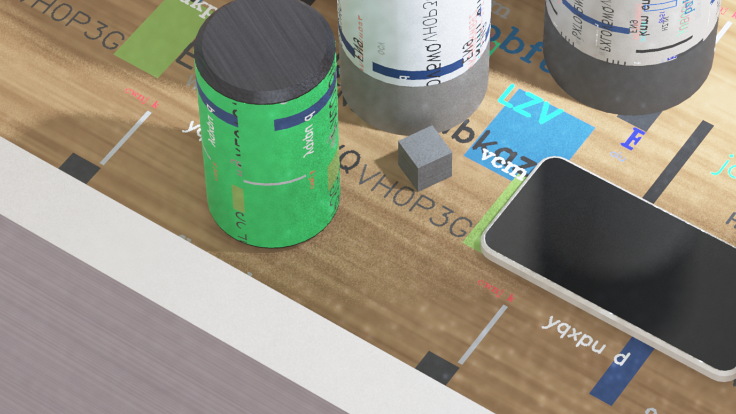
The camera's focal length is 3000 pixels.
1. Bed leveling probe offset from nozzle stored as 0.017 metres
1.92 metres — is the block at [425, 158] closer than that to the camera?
Yep
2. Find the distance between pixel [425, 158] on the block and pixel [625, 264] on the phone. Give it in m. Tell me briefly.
Just about 0.11 metres.
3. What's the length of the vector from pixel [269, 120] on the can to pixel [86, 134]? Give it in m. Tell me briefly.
It's about 0.16 metres.
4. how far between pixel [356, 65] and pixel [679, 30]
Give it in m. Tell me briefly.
approx 0.16 metres
